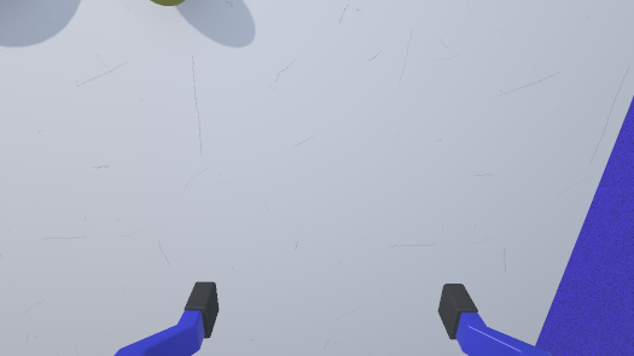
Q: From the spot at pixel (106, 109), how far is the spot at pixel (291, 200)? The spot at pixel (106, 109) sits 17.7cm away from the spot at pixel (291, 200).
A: 17.7cm
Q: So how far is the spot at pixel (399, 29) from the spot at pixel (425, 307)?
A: 28.5cm
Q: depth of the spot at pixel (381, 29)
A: 28.1cm
